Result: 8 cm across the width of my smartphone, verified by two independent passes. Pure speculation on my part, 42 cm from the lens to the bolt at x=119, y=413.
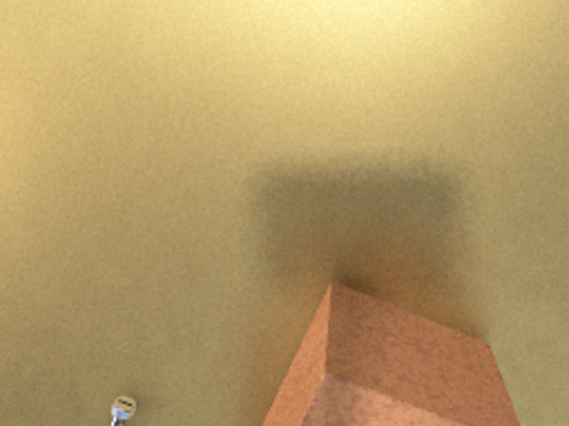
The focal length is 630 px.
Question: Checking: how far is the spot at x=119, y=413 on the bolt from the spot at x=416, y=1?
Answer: 24.8 cm

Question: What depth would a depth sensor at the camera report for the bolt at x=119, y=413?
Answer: 33.6 cm

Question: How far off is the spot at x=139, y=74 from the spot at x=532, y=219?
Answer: 19.4 cm

